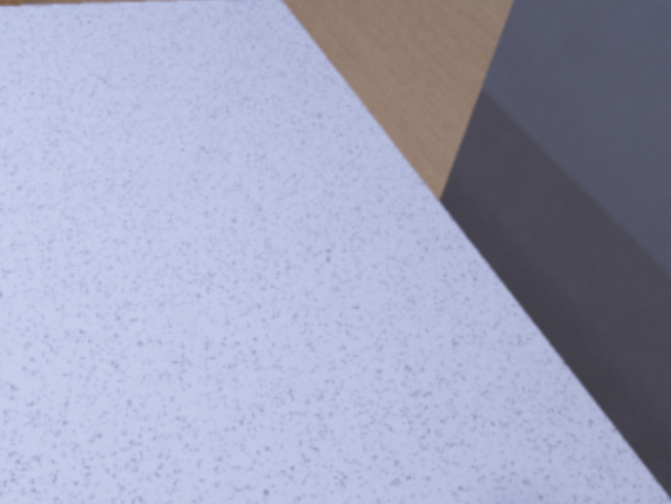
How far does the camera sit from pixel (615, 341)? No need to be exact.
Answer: Approximately 72 cm.
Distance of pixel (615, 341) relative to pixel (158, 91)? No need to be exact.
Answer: Approximately 51 cm.
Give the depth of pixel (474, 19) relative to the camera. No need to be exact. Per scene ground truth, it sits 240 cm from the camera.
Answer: 240 cm.
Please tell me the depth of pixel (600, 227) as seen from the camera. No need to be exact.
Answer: Approximately 67 cm.
